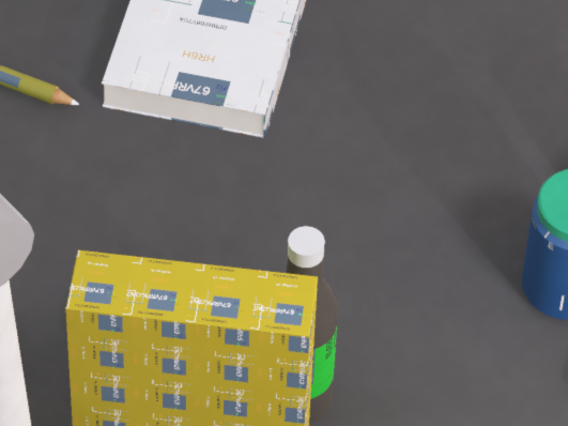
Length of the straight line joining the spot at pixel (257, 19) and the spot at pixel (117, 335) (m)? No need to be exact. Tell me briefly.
I'd say 0.6 m.
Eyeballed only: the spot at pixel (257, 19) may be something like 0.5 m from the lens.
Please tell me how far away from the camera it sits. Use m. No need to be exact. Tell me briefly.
Maybe 2.8 m.
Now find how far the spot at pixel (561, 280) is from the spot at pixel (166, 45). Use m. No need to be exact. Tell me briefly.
About 0.5 m apart.
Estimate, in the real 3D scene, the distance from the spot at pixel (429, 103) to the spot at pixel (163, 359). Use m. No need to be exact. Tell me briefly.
I'd say 0.6 m.
